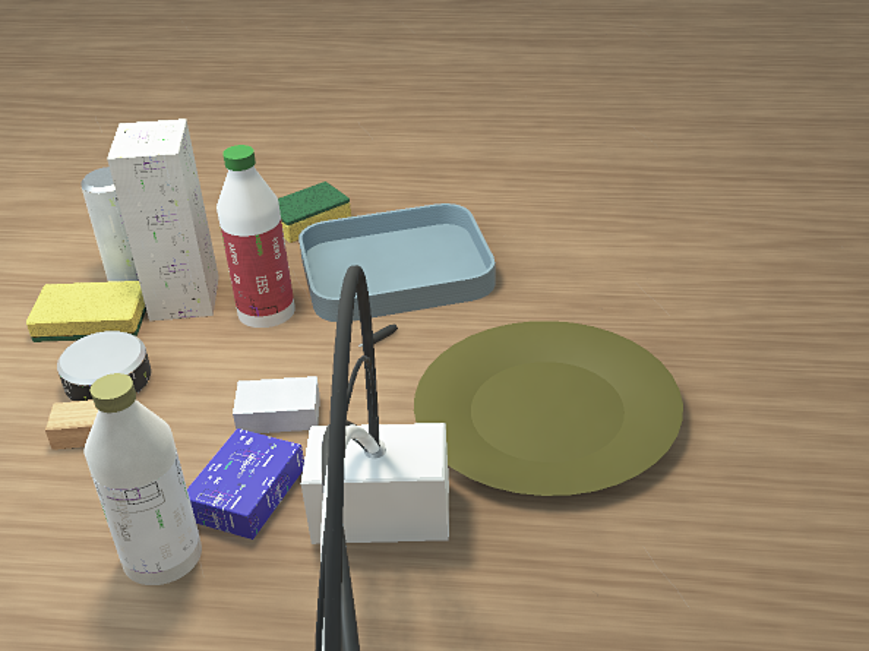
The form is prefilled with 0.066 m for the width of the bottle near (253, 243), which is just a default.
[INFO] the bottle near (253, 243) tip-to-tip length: 0.197 m
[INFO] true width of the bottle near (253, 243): 0.058 m
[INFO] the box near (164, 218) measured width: 0.081 m
